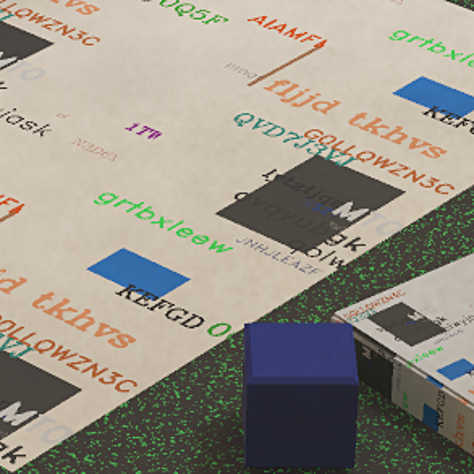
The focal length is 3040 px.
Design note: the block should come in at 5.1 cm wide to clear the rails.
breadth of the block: 2.9 cm
